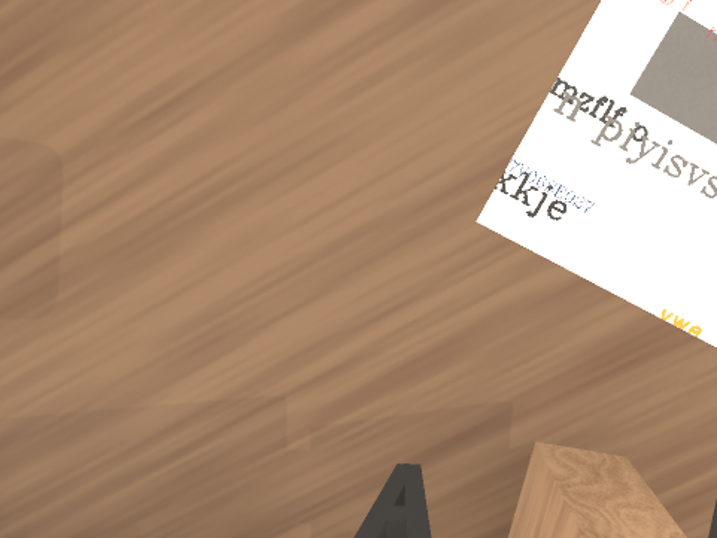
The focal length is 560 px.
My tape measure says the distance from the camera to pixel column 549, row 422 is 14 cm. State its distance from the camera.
14 cm.
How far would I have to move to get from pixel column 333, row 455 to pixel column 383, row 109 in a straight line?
8.6 cm
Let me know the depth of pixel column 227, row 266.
It's 13.4 cm away.
